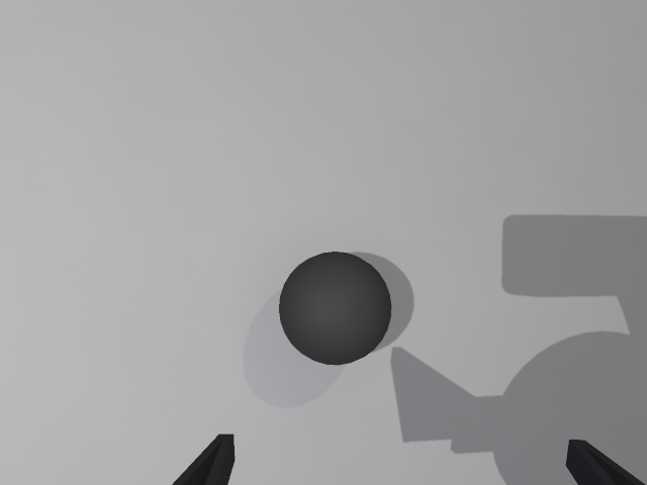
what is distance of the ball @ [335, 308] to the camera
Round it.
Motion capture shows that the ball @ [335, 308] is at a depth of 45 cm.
45 cm from the camera.
